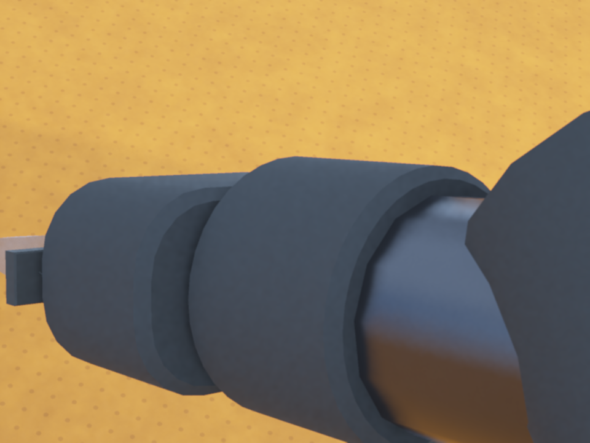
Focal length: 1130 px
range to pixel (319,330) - 24.9 cm
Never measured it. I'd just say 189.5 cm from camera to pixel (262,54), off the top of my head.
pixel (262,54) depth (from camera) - 195.3 cm
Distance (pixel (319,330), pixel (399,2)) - 194.4 cm
